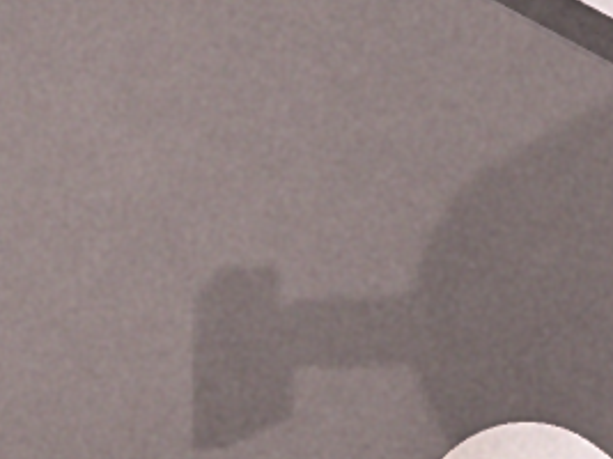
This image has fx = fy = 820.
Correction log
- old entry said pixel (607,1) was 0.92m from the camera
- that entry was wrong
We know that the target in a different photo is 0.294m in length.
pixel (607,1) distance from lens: 1.012m
